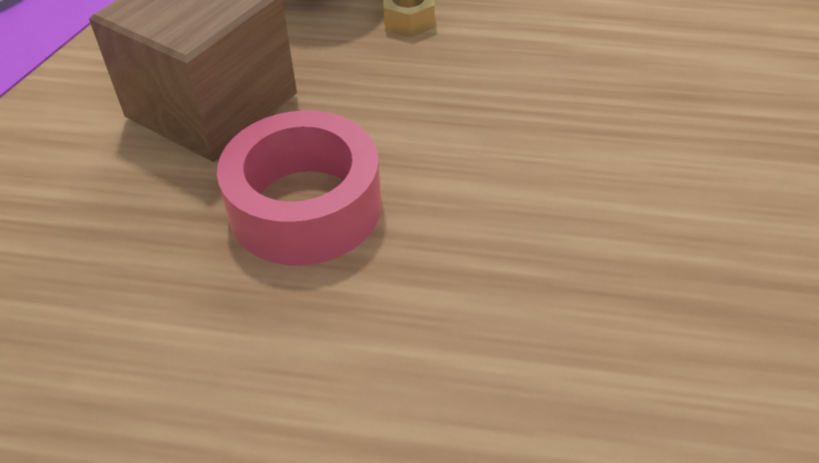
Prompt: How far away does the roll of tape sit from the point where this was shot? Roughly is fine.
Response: 23 centimetres

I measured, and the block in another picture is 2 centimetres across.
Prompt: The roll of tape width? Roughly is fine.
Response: 5 centimetres

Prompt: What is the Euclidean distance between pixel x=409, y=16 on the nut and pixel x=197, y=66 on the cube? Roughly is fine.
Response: 9 centimetres

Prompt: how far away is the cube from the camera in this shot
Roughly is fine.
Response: 24 centimetres

